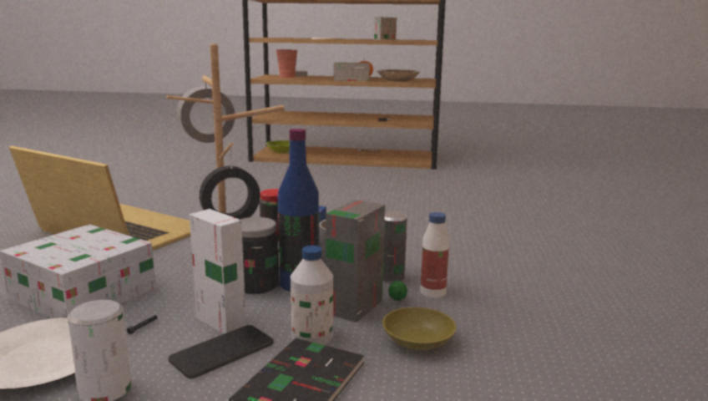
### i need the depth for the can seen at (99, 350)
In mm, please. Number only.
726

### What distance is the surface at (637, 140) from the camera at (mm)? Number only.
2710

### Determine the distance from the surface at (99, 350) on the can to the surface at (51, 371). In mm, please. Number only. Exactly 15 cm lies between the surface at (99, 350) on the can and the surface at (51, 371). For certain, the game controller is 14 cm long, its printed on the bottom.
150

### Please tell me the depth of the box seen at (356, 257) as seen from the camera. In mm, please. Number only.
944

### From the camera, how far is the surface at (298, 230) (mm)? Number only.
1051

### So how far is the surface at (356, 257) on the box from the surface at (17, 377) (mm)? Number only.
517

